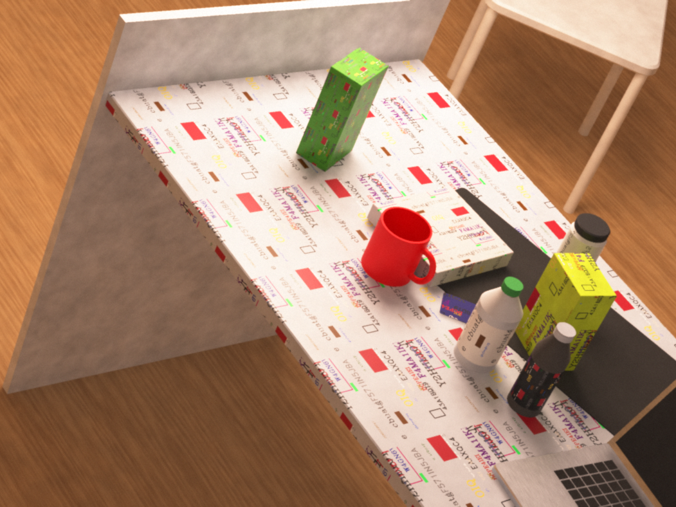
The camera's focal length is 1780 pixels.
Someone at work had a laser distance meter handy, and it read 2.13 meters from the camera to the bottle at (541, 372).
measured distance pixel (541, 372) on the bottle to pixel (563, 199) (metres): 1.58
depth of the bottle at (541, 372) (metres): 2.13
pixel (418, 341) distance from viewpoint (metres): 2.21
